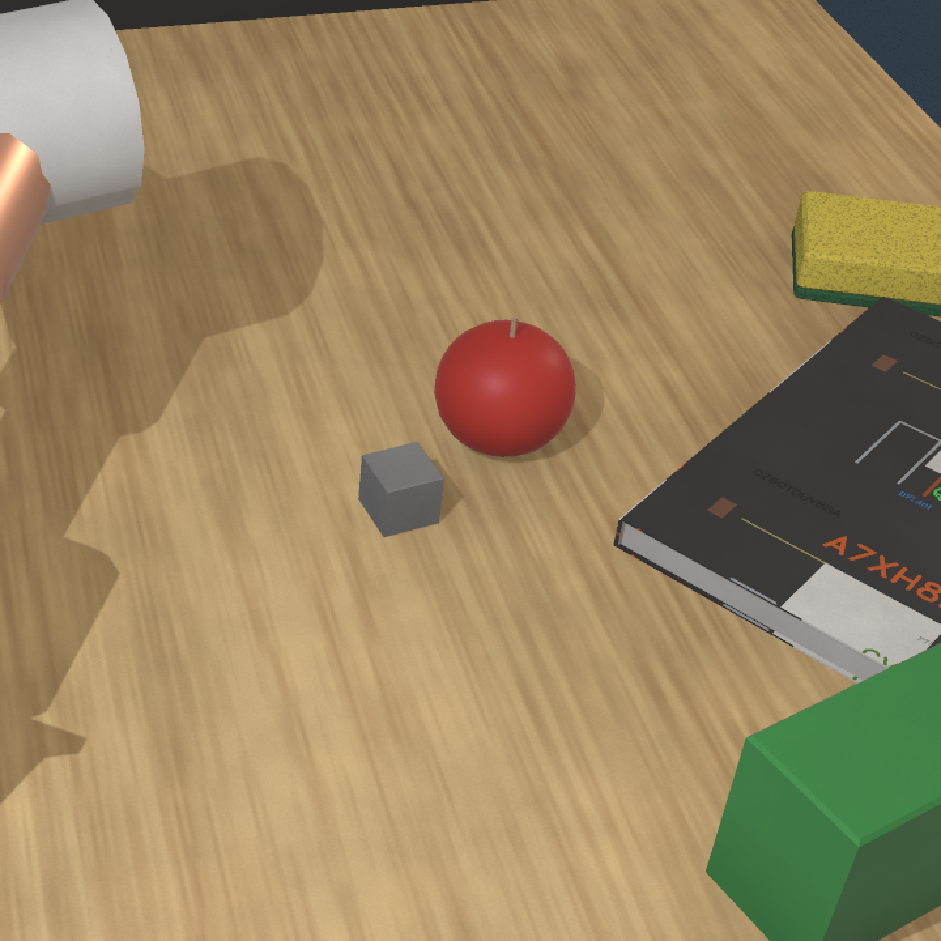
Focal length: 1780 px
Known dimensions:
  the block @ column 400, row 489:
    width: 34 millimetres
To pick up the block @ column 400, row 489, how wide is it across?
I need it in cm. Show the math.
Actual size ≈ 3.4 cm, as given
There's nothing to calculate: the width is 3.4 cm.
